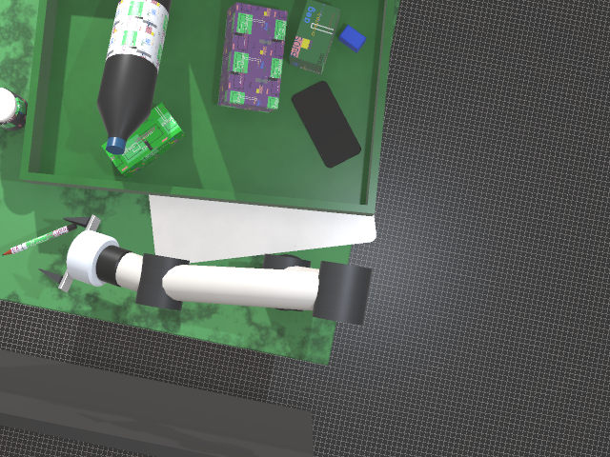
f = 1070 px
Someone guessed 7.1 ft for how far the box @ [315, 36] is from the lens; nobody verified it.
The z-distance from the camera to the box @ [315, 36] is 5.9 ft.
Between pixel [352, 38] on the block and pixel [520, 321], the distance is 3.4 ft.
